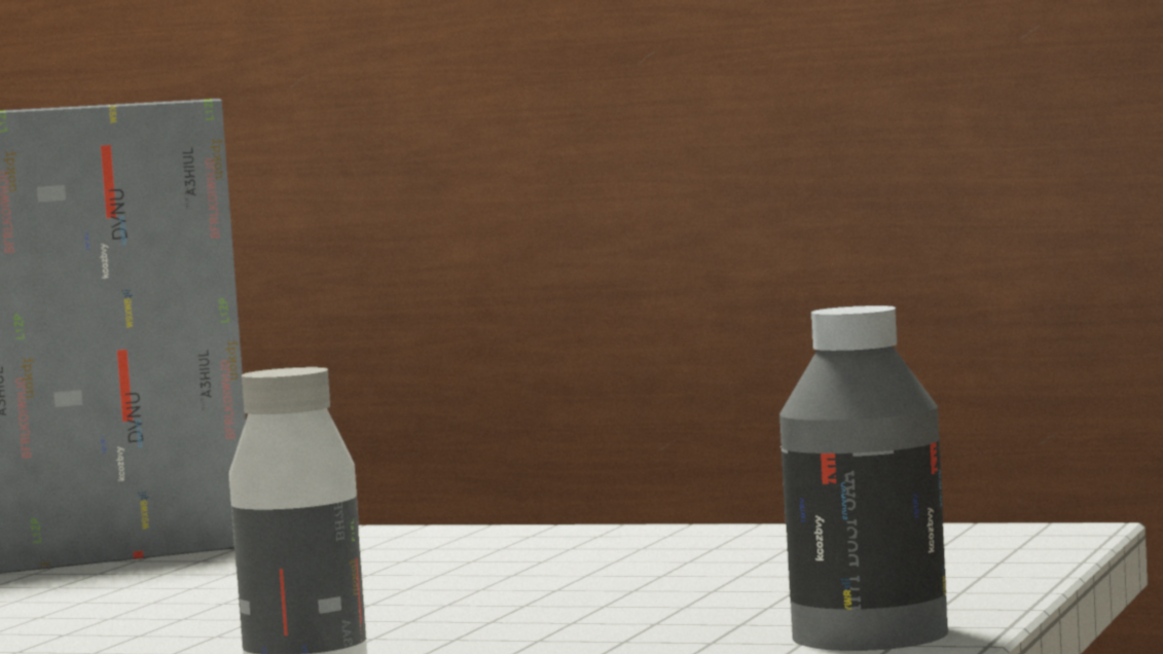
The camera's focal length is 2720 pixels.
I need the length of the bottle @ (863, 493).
It's about 0.122 metres long.

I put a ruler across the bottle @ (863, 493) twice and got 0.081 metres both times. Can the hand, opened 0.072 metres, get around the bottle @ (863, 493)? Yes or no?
No

